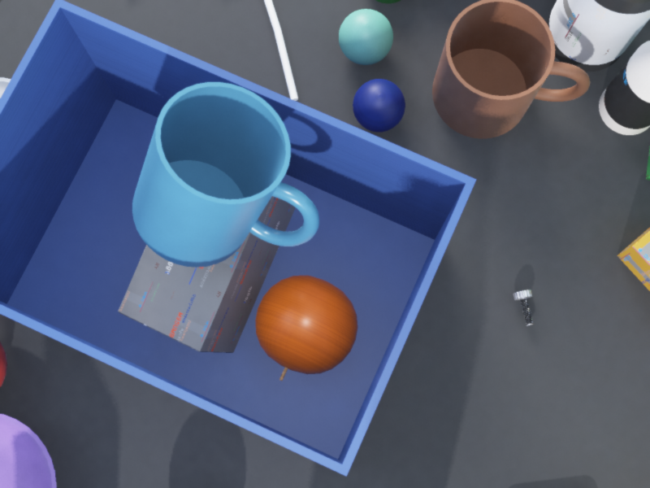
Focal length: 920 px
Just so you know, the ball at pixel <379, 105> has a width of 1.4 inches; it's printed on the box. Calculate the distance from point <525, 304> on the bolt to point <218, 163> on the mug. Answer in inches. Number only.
9

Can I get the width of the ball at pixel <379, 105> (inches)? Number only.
1.4

